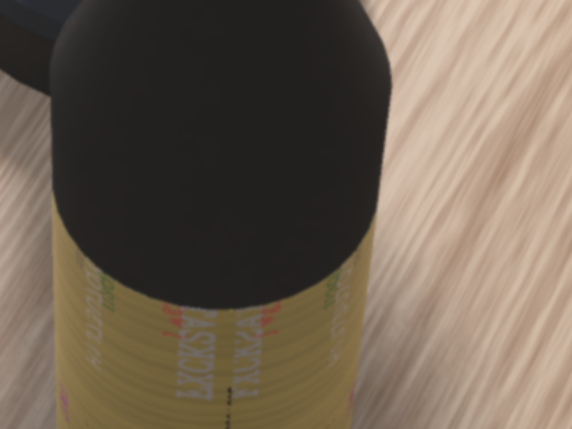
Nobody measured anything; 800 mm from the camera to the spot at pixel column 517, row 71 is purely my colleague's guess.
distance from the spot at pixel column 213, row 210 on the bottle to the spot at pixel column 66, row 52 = 49 mm
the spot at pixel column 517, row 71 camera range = 906 mm
